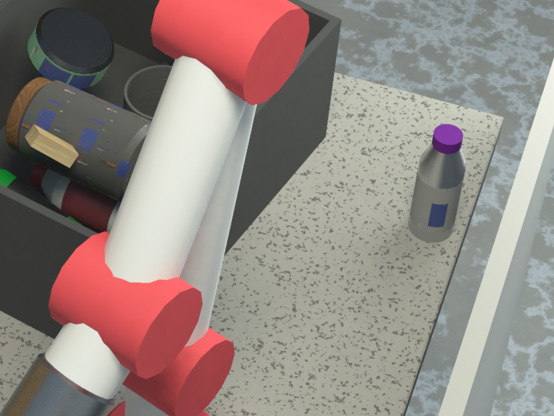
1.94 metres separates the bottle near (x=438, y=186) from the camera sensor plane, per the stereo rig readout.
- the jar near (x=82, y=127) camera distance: 1.88 metres
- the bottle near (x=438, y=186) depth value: 1.94 metres
